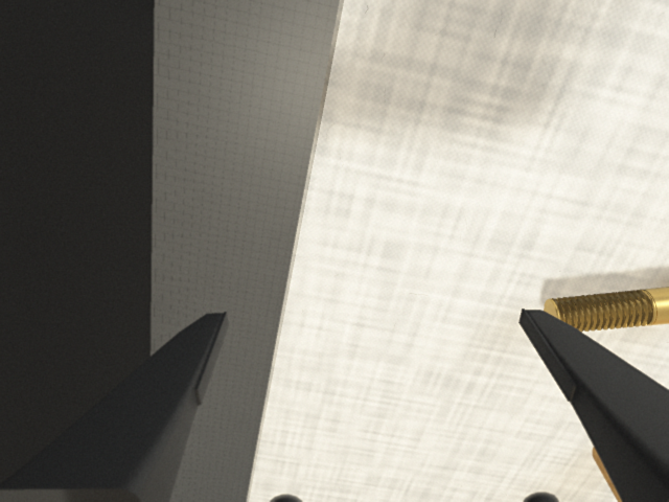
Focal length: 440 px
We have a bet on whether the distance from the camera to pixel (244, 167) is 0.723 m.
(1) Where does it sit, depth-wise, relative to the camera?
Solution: About 0.874 m.
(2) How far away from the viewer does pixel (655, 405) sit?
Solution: That's 0.082 m.
